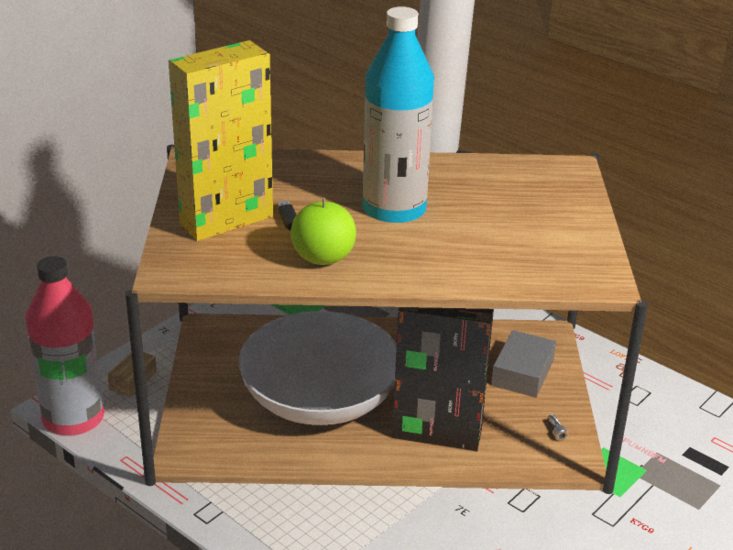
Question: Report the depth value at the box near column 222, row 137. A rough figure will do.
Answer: 121 centimetres.

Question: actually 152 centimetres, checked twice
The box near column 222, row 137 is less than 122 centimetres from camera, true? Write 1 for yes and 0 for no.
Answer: 0

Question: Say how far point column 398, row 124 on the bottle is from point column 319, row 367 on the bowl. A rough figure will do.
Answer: 45 centimetres.

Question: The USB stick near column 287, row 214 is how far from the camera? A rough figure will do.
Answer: 161 centimetres.

